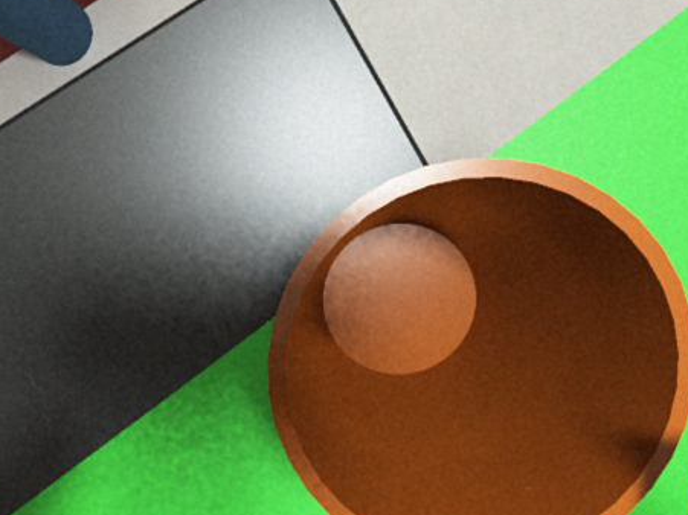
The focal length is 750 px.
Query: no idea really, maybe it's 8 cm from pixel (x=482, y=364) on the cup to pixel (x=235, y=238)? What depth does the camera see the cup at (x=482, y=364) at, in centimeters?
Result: about 20.4 centimeters
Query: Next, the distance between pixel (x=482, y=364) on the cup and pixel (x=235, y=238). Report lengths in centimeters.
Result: about 7.8 centimeters
